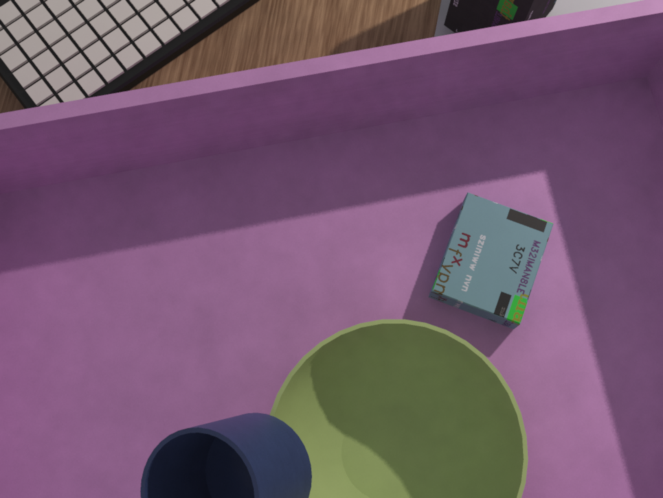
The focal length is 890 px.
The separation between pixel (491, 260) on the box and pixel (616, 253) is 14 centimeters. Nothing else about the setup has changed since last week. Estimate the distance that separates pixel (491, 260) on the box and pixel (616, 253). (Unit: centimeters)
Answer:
14
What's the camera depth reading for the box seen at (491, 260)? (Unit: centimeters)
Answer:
88.9
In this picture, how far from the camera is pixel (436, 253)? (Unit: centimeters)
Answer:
92.3
